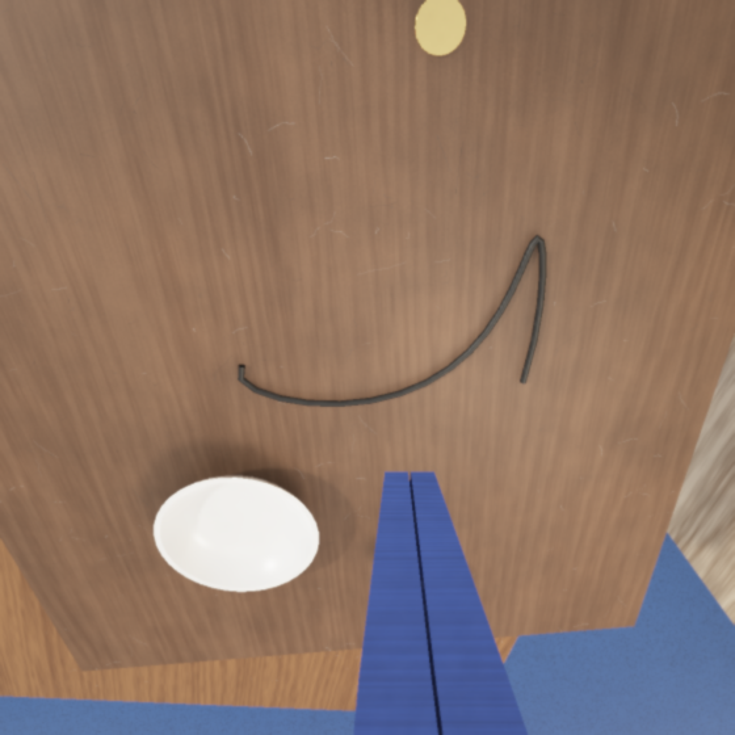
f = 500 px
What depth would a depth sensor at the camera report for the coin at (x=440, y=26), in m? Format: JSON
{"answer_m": 0.186}

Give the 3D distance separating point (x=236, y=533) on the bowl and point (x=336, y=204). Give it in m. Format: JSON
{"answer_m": 0.207}

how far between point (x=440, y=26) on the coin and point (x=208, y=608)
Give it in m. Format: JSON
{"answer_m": 0.364}

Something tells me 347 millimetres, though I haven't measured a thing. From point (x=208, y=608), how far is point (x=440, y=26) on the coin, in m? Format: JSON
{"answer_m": 0.364}

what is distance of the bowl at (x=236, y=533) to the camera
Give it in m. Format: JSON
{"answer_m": 0.309}

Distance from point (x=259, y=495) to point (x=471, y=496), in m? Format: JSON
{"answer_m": 0.129}

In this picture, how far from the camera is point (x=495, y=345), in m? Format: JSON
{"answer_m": 0.257}

